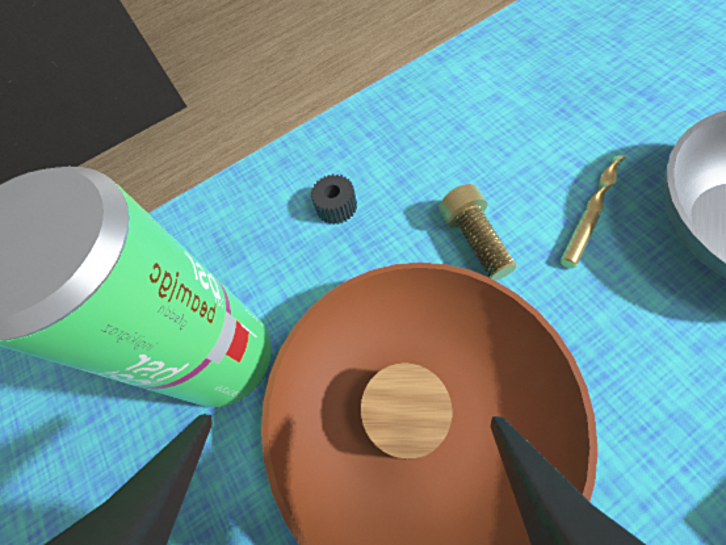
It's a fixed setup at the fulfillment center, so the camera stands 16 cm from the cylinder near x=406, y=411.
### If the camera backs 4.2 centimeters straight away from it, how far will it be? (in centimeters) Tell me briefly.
Going by the figure you gave, it's 20.2 centimeters.

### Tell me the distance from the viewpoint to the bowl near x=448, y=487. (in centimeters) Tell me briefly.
The depth is 16.6 centimeters.

